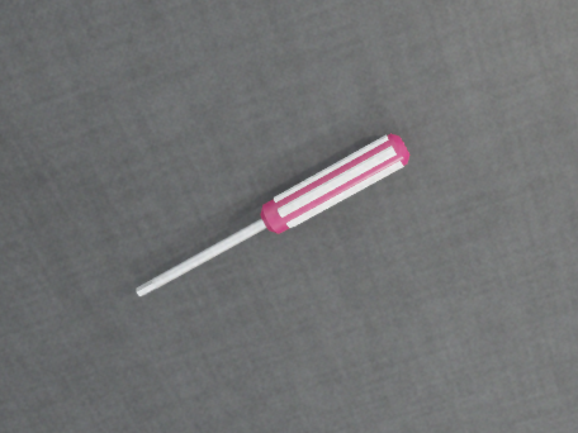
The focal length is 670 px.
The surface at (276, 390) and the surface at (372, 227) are 11.1 cm apart.
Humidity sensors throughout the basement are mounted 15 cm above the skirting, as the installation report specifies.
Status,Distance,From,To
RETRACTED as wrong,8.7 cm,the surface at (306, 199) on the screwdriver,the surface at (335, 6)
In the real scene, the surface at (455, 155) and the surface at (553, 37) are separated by 7 cm, point to point.
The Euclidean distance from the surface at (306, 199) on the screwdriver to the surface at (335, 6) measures 8.9 cm.
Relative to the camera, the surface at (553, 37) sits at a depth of 29.8 cm.
